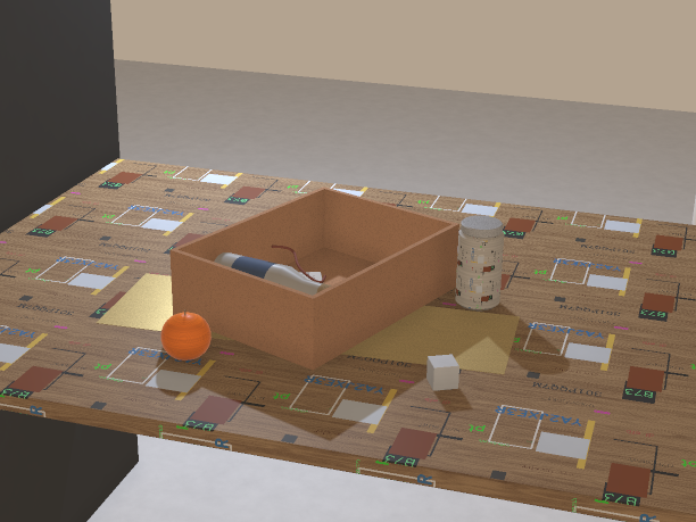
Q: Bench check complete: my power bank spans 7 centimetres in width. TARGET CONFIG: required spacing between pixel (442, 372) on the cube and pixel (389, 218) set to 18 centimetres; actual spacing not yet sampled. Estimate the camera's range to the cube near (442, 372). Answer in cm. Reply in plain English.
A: The z-distance from the camera to the cube near (442, 372) is 179 centimetres.
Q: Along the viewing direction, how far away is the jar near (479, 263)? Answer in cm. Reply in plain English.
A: The distance between the lens and the jar near (479, 263) is 202 centimetres.
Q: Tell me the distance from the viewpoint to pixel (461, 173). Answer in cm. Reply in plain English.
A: Pixel (461, 173) has a depth from the camera of 526 centimetres.
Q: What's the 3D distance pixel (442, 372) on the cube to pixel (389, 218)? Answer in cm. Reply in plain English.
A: From pixel (442, 372) on the cube to pixel (389, 218) it is 46 centimetres.
